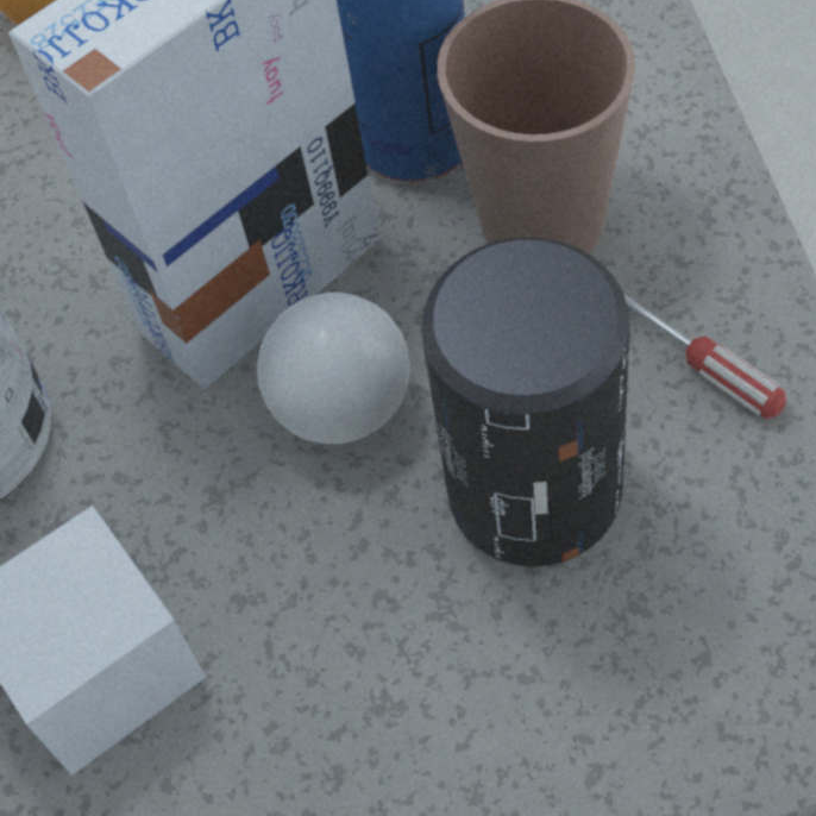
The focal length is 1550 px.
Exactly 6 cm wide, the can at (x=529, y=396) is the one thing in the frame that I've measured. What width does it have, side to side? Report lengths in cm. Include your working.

Physical size = 6.0 cm (from the question)
So the width is 6.0 cm.
